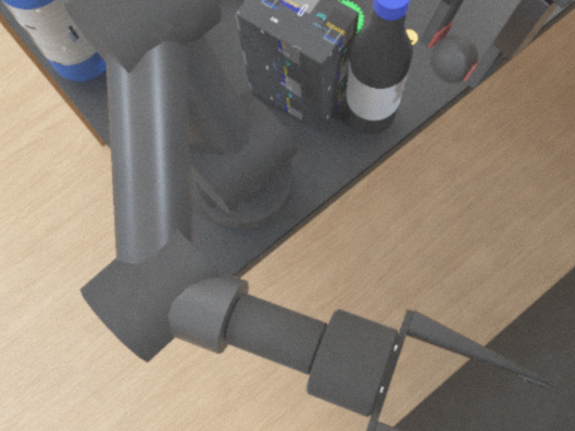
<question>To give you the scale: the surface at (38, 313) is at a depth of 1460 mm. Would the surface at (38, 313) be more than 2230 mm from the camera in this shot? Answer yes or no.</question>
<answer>No.</answer>
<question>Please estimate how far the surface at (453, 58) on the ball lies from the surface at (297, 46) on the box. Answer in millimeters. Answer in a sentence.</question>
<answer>It comes to 128 mm.</answer>
